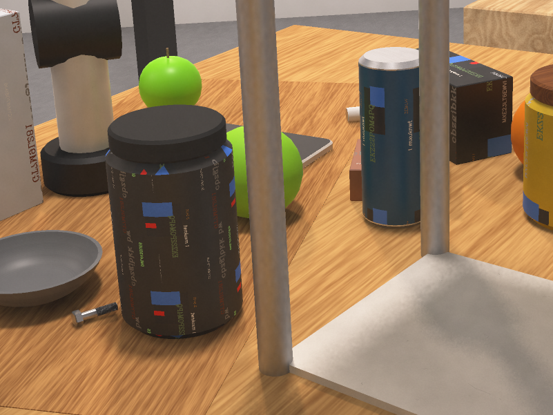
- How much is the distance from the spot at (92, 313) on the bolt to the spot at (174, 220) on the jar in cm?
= 10.6
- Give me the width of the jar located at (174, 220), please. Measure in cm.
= 7.8
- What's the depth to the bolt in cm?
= 70.6
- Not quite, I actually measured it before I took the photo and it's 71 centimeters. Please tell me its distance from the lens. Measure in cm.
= 71
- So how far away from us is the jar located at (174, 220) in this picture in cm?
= 65.5
